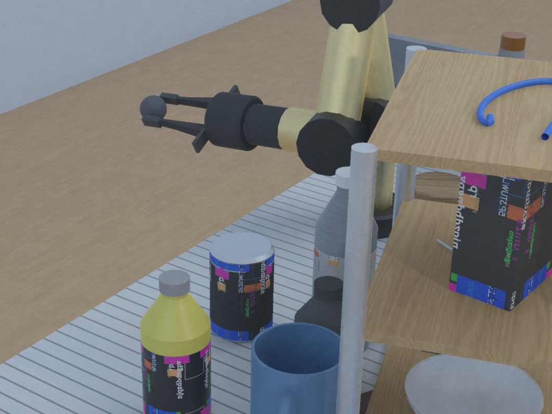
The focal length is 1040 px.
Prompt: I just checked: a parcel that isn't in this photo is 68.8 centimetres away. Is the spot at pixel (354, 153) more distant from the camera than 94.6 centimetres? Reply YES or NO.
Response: NO

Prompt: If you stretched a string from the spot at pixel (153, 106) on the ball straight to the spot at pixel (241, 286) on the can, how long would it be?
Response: 43.9 centimetres

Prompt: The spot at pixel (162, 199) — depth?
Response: 312.2 centimetres

